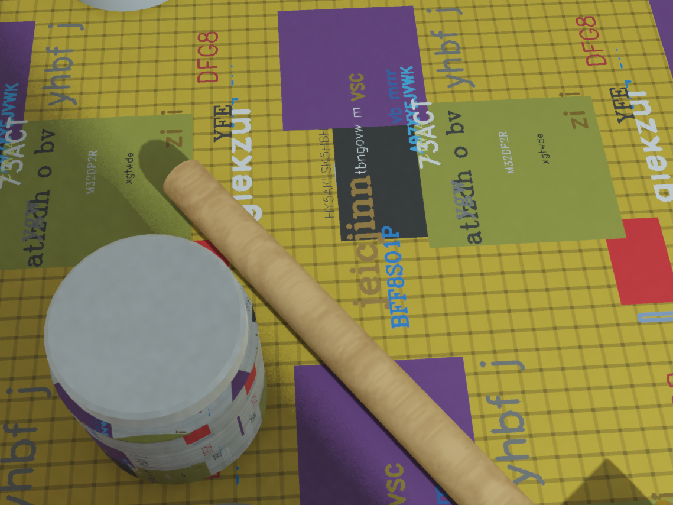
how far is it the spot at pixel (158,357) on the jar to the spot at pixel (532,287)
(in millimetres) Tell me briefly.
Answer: roughly 209mm
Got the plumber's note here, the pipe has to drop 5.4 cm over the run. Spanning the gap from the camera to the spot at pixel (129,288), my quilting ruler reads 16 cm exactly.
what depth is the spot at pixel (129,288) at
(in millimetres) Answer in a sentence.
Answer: No need to estimate: it's 160mm.
